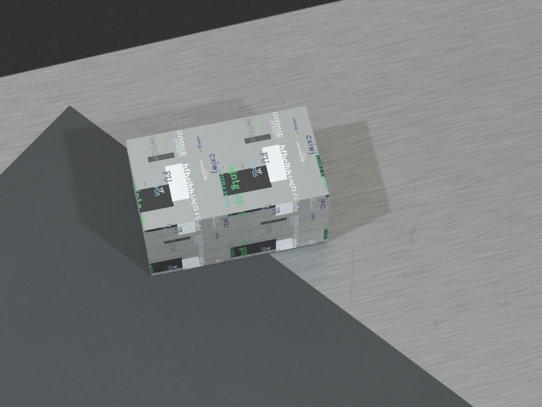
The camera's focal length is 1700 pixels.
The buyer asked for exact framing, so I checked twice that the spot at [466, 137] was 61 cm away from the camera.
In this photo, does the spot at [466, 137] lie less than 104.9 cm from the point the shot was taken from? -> yes
